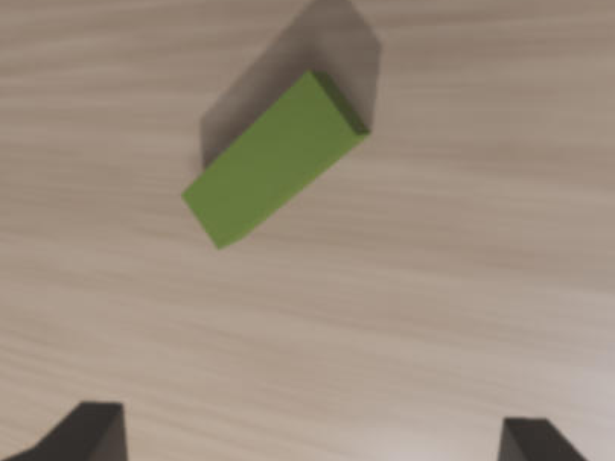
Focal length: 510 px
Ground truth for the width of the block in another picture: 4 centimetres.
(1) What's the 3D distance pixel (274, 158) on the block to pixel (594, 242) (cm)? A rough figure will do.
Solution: 11 centimetres
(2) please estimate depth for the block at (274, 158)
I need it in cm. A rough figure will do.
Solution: 18 centimetres
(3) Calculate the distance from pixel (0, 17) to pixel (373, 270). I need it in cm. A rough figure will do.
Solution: 22 centimetres
